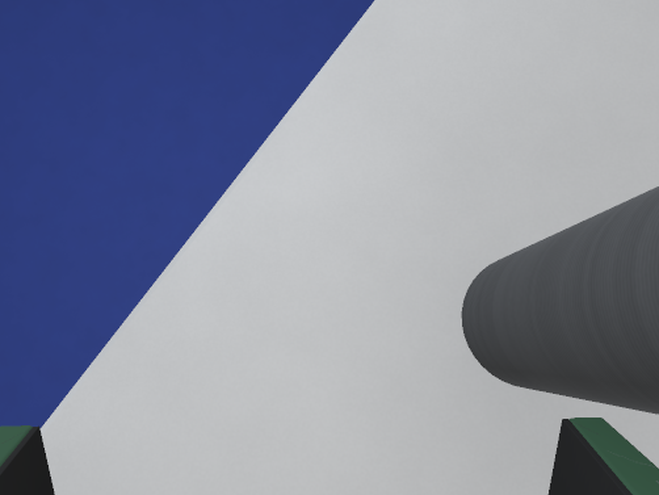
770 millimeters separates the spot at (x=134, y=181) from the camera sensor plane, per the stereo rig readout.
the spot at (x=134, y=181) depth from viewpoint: 770 millimeters.
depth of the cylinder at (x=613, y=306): 48 millimeters.
